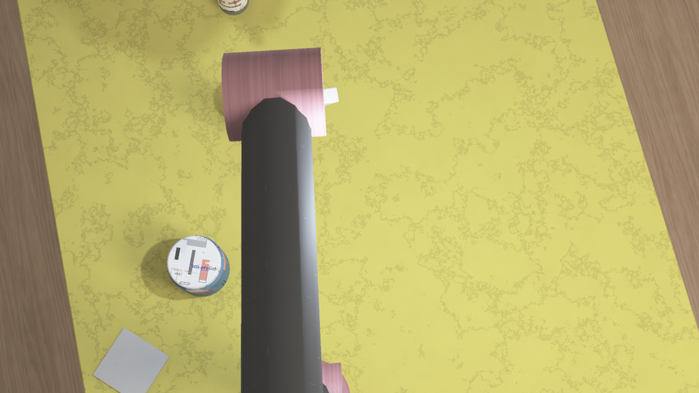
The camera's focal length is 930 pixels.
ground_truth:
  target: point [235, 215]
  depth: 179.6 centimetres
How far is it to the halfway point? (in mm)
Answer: That would be 898 millimeters.
